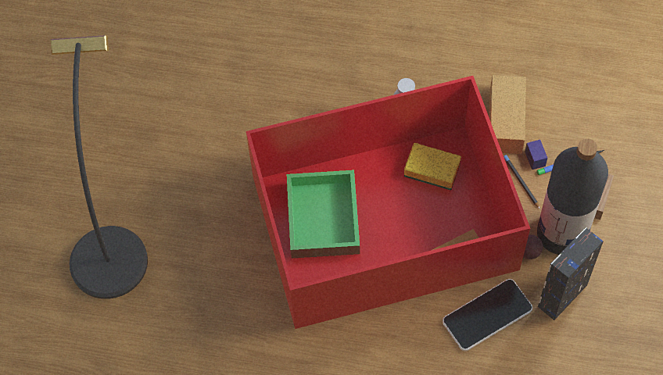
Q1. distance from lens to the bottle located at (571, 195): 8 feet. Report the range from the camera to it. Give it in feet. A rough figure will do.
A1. 8 feet

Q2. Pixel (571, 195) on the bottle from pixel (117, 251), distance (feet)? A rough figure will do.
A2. about 3 feet

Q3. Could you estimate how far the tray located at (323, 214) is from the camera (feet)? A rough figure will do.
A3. about 9 feet

